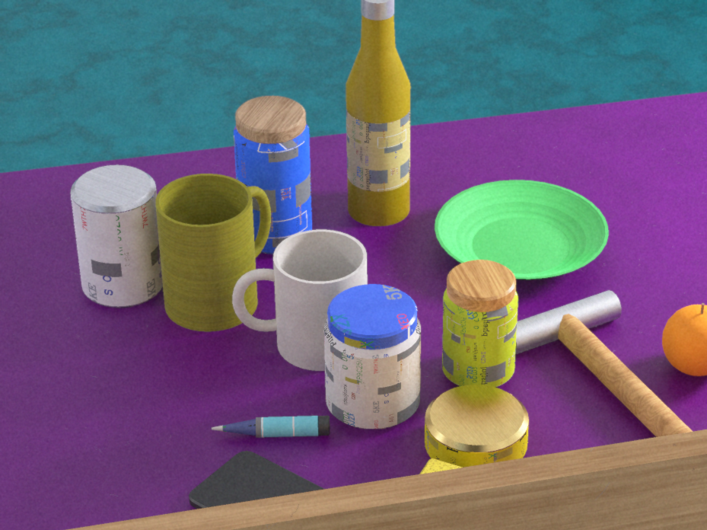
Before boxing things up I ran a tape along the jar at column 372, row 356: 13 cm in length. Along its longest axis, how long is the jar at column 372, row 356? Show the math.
True size = 13.0 cm (as stated)
So the length is 13.0 cm.
